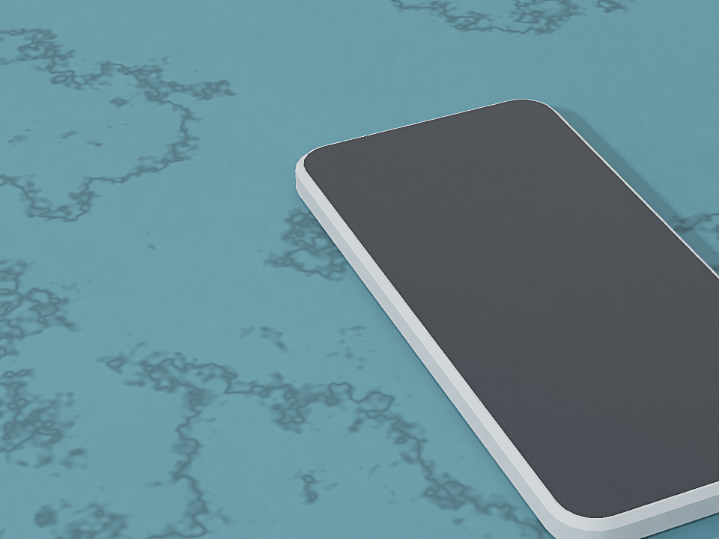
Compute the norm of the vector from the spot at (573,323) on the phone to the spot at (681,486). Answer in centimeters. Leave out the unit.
5.5
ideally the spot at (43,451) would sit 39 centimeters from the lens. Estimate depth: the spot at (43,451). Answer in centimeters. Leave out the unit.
41.3
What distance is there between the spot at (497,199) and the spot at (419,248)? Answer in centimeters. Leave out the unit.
2.8
